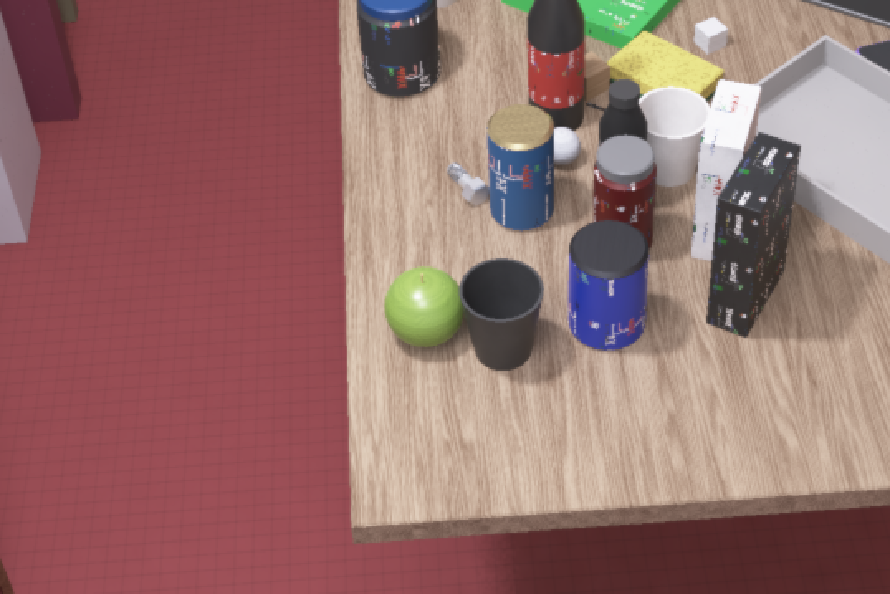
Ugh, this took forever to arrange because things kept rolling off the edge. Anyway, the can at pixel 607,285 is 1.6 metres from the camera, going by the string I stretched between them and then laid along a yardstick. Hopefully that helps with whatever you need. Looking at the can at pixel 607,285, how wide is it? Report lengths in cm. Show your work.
Distance from the camera: about 160.0 cm (your figure)
Opposite edges: (569, 285), (645, 285)
Span in pixels = 645 - 569 = 76 px
Focal length: about 1750 px
True span = distance from the camera * span in pixels / focal length = 160.0 * 76 / 1750 = 6.9 cm
